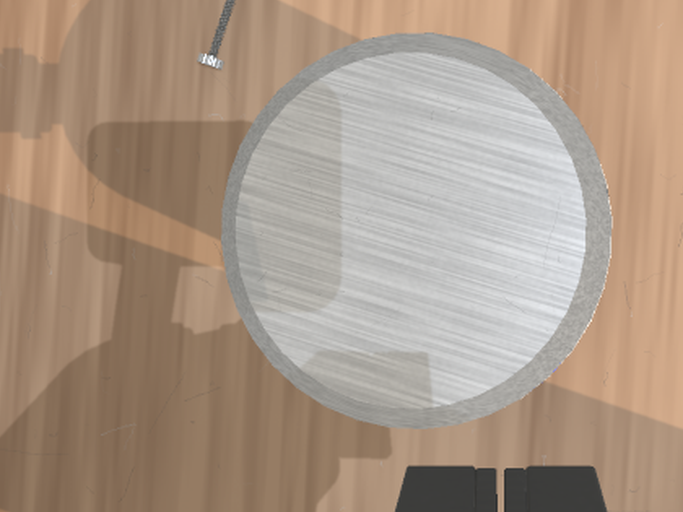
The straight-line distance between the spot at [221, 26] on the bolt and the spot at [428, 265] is 0.156 m.
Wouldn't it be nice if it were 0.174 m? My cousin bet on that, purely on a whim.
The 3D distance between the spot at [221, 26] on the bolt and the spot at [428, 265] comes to 0.156 m.
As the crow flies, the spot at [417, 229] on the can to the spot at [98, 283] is 0.17 m.
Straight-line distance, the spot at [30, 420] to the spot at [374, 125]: 0.194 m.
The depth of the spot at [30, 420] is 0.324 m.
